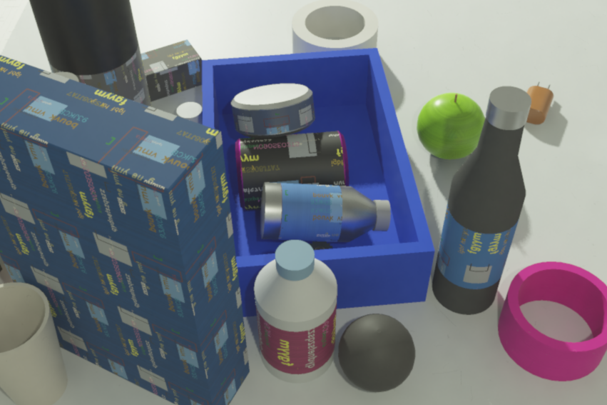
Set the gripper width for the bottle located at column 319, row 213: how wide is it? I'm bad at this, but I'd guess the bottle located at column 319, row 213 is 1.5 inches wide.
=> 2.1 inches.
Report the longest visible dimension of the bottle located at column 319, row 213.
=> 4.9 inches.
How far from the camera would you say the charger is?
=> 33.9 inches.
